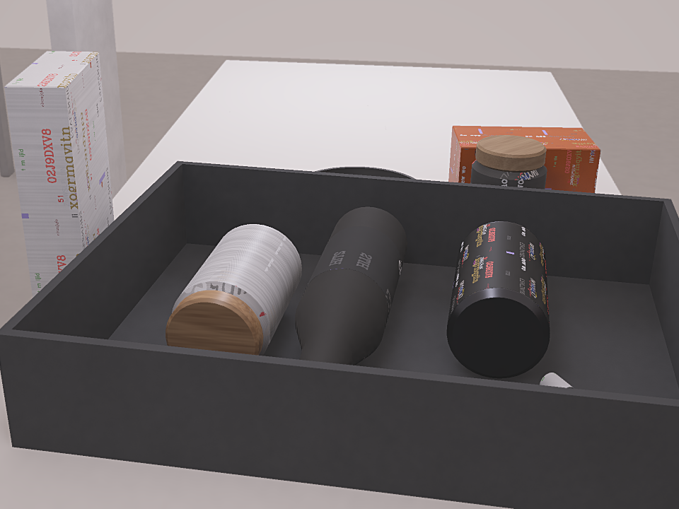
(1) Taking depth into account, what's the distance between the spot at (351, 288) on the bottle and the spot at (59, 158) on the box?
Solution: 0.203 m
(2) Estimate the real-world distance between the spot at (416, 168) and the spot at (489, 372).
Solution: 0.43 m
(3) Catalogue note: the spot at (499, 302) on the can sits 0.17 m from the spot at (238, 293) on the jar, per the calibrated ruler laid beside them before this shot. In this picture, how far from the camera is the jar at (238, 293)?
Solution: 0.605 m
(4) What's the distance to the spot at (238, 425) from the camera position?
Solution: 0.524 m
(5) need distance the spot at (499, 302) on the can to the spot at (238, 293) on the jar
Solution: 0.17 m
